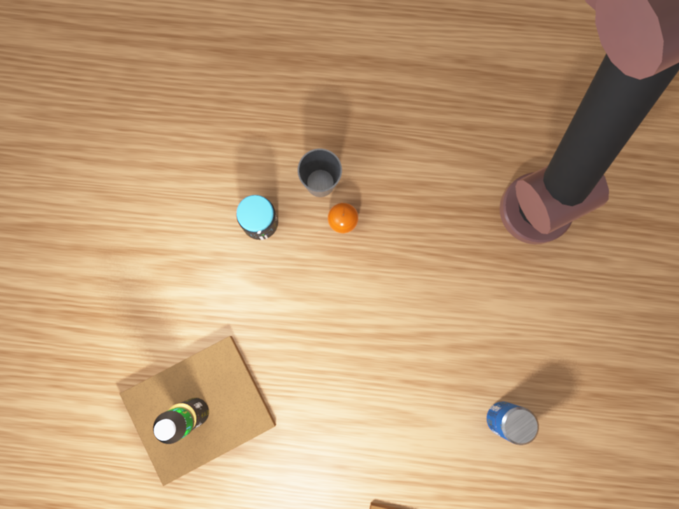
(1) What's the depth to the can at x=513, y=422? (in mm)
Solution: 1170 mm.
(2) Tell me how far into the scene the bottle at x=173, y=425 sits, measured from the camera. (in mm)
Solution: 1015 mm.
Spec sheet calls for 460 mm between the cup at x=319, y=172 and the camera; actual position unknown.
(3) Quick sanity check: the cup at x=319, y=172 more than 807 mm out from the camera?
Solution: Yes.
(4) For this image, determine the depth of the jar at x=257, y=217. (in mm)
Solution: 1232 mm.
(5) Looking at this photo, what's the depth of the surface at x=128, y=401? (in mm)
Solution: 1251 mm.
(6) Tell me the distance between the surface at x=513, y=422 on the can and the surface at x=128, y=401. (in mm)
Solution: 714 mm.
